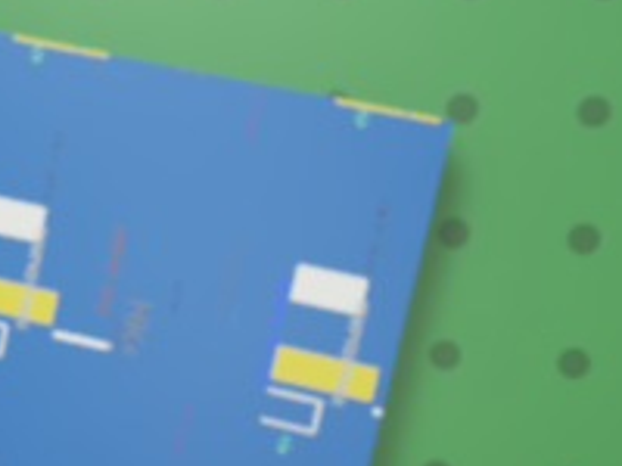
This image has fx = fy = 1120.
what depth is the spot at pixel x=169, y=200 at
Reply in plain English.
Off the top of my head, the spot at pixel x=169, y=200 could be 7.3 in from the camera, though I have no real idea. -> Maybe 10.1 in.
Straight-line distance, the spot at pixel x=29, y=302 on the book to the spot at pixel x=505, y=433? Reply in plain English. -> Looks like 4.6 in.
